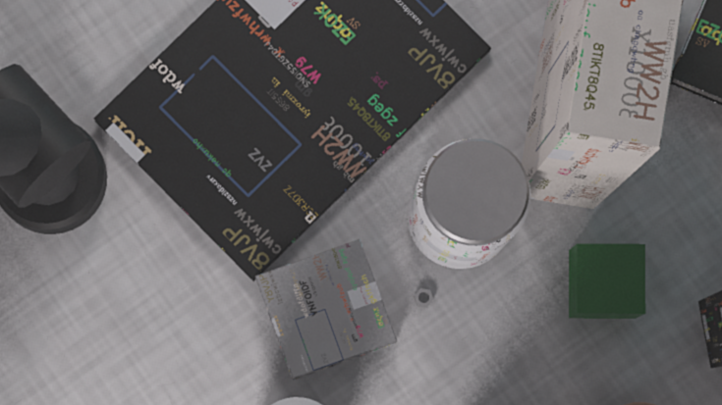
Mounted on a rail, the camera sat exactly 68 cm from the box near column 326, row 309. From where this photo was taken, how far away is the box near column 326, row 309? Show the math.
Depth ≈ 68.0 cm (from the question)
There's nothing to calculate: the depth is 68.0 cm.
